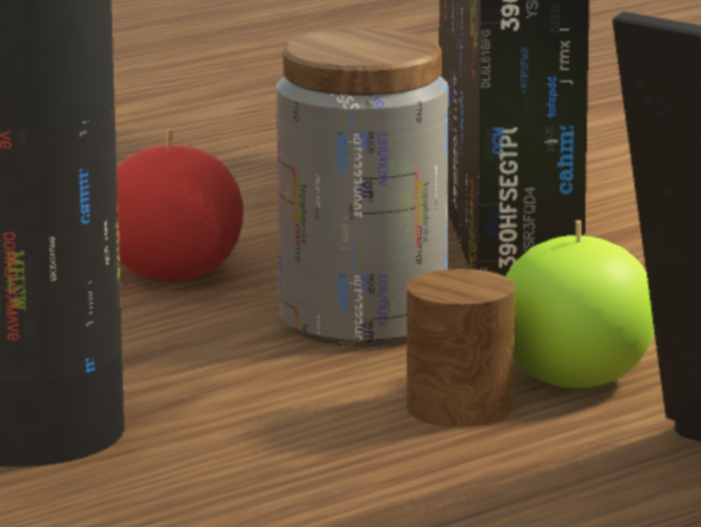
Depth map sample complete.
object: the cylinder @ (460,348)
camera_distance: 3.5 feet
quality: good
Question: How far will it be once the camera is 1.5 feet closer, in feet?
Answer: It works out to 2 feet.

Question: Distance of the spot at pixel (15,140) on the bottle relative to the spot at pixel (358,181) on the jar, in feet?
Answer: Straight line: 0.6 feet.

